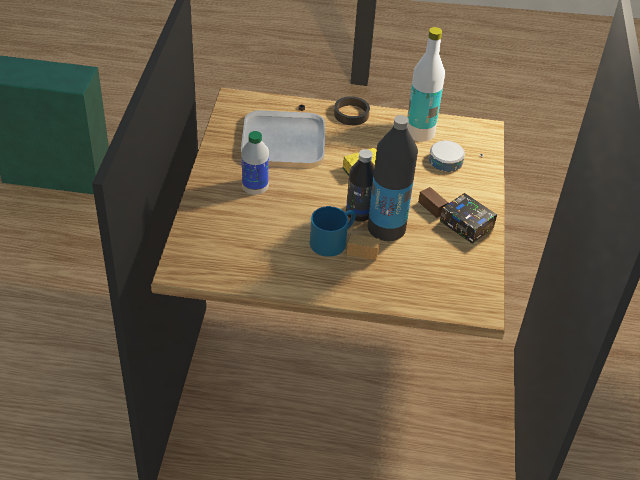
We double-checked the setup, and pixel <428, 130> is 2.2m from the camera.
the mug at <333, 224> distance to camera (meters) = 2
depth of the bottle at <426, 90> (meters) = 2.1
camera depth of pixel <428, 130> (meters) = 2.2
